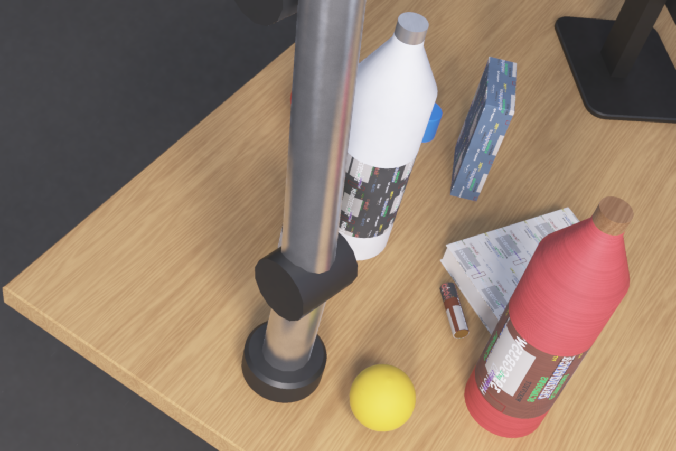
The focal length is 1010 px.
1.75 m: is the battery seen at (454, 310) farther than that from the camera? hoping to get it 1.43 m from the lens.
nope
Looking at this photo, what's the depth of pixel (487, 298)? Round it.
1.12 m
